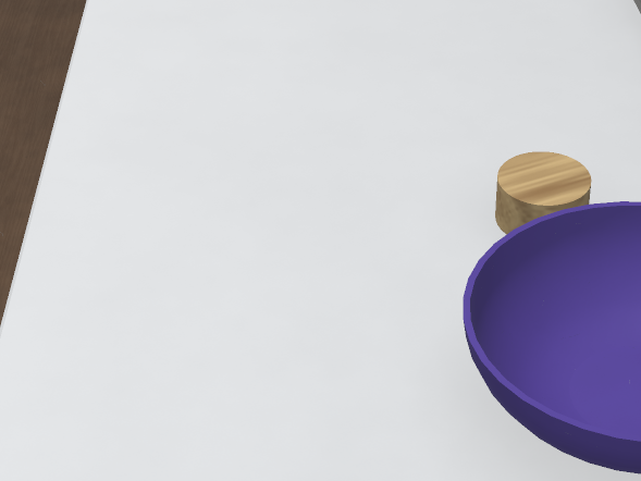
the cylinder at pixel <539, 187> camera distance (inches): 34.1
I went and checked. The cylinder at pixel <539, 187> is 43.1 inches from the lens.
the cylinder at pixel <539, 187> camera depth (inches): 43.1
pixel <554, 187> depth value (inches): 43.1
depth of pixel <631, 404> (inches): 38.5
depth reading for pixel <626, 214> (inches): 40.5
